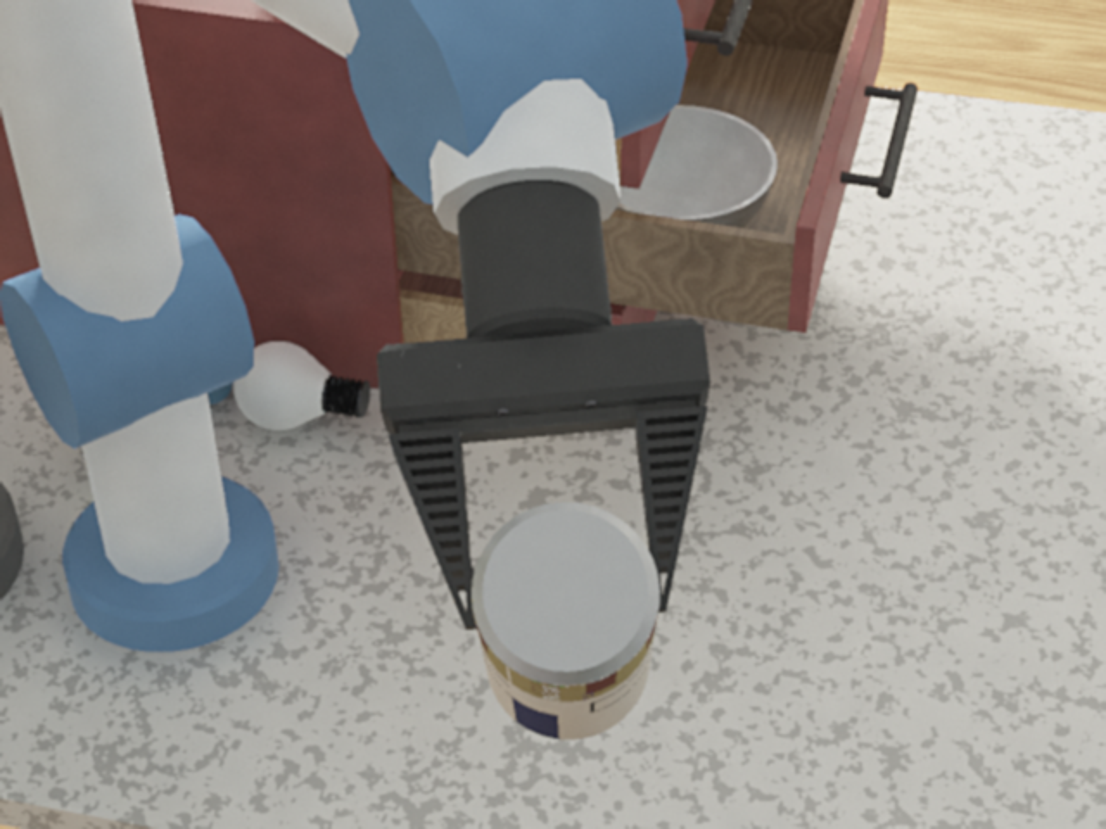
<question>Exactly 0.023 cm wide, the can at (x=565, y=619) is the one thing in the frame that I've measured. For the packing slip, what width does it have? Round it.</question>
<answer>It looks closer to 6 cm, so I'd double-check that 0.023 cm.</answer>
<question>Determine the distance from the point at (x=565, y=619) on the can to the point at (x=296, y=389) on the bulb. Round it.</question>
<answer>66 cm</answer>
